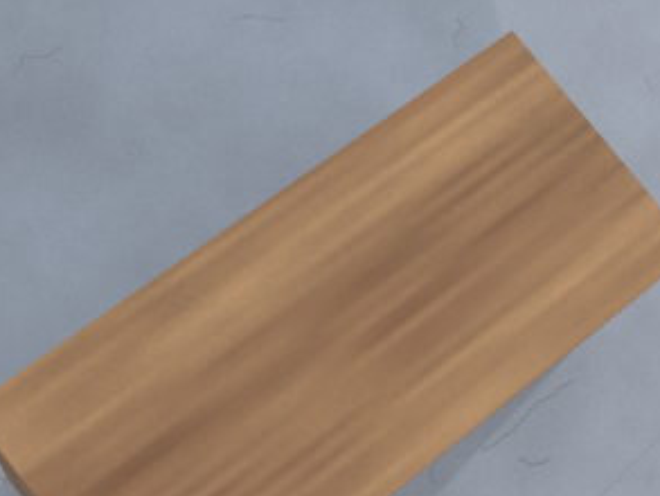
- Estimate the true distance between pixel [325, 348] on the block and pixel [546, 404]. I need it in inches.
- It's about 3.6 inches.
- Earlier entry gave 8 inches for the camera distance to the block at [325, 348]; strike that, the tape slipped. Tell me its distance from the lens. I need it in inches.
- I'd say 8.7 inches.
